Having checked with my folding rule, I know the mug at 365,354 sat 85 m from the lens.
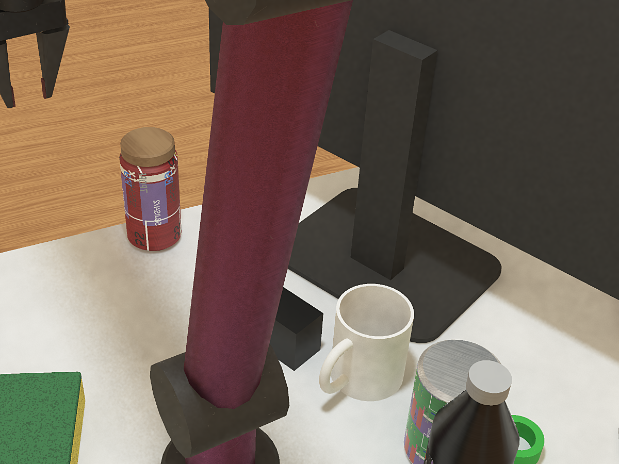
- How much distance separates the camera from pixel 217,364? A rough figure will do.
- ~64 cm
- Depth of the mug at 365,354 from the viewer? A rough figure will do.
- I think there's been a mix-up: it looks like 85 cm, not 85 m.
